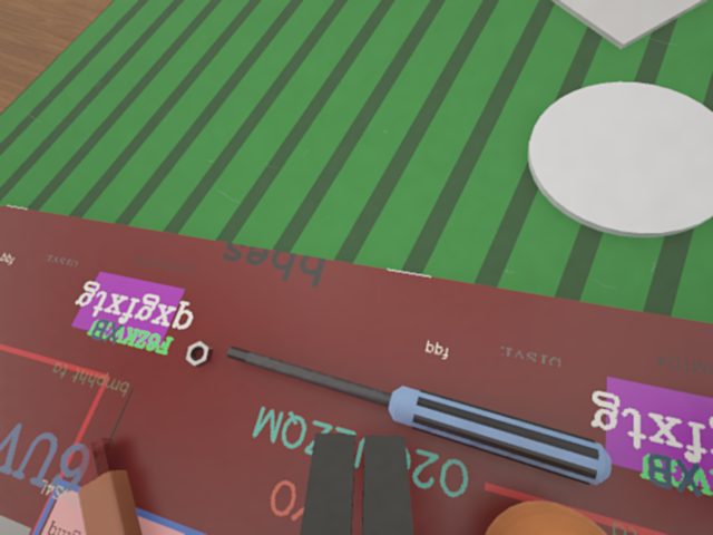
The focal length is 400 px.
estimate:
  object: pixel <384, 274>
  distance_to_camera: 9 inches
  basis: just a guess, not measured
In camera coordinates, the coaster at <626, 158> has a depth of 7 inches.
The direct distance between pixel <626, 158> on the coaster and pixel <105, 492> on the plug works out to 11 inches.
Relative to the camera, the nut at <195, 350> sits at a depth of 7 inches.
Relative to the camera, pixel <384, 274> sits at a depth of 7 inches.
